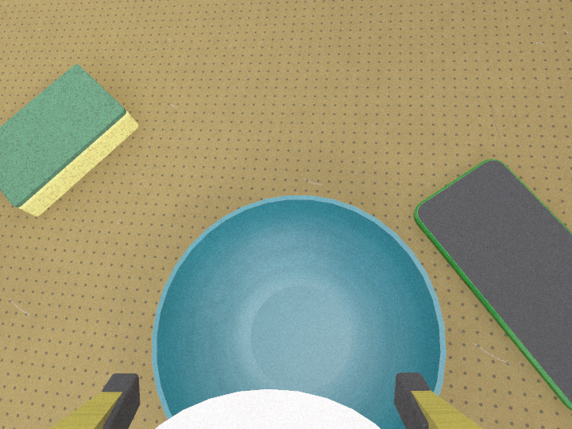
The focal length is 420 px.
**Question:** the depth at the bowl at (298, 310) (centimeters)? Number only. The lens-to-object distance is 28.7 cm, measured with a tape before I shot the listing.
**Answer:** 28.7

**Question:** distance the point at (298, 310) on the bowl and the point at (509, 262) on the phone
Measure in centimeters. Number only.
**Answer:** 14.4

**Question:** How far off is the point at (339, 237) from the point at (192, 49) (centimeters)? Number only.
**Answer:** 23.3

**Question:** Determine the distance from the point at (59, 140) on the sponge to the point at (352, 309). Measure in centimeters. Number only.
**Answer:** 26.5

